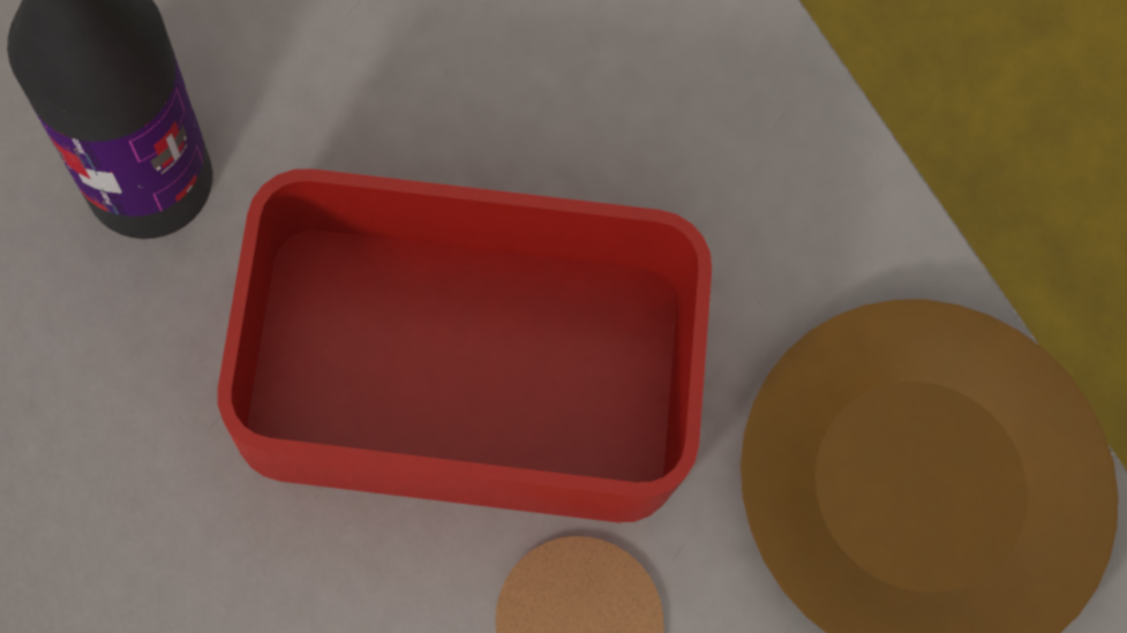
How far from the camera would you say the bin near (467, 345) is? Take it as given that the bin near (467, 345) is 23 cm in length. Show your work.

Actual size = 23.0 cm, as given
Edge pixels: (229, 318), (703, 373)
Size in pixels = sqrt((703 - 229)**2 + (373 - 318)**2) = 477 px
Focal length ~ 1640 px
Depth = focal length * actual size / size in pixels = 1640 * 23.0 / 477 = 79.1 cm
